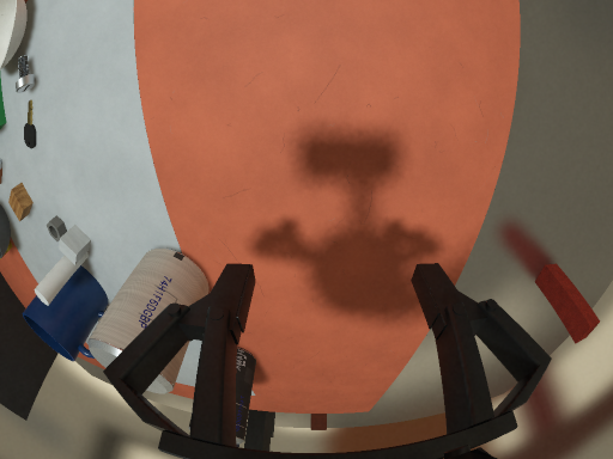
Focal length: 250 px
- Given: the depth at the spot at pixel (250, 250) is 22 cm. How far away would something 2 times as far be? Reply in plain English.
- That comes to 44 cm.
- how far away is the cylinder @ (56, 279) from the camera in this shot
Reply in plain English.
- 17.7 cm.
